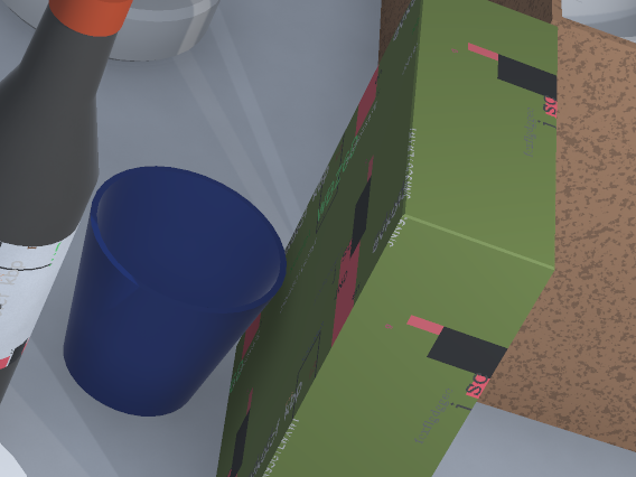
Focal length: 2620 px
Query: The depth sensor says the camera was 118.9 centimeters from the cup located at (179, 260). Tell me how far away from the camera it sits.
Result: 118.9 centimeters.
